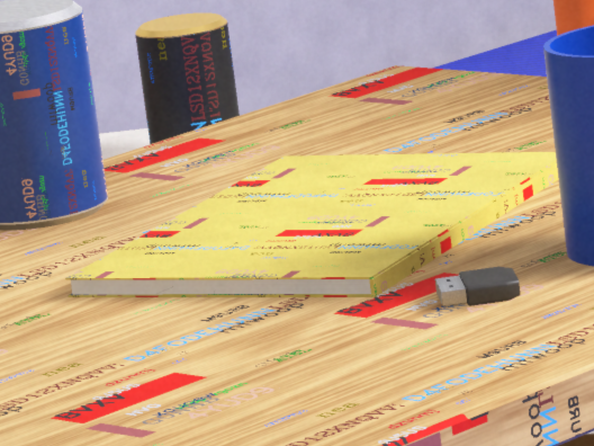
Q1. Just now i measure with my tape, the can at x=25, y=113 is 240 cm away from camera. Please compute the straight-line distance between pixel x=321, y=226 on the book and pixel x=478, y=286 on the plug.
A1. I get 17 cm.

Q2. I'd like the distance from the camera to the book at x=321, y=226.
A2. Depth: 230 cm.

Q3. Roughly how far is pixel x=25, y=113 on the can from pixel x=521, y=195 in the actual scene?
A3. It comes to 26 cm.

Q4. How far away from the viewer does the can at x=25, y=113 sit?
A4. Depth: 240 cm.

